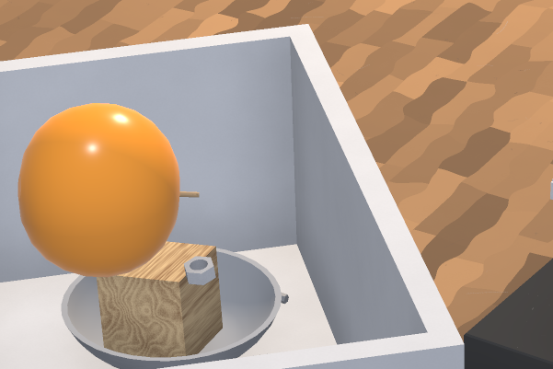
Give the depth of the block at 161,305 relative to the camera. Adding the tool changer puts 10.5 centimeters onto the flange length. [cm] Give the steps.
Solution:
Physical size ≈ 5.8 cm
Edge pixels: (99, 305), (219, 295)
Size in pixels = √((219 - 99)² + (305 - 295)²) = 120 px
Focal length ≈ 2350 px
Distance = focal length × physical size / size in pixels = 2350 × 5.8 / 120 = 113.6 cm
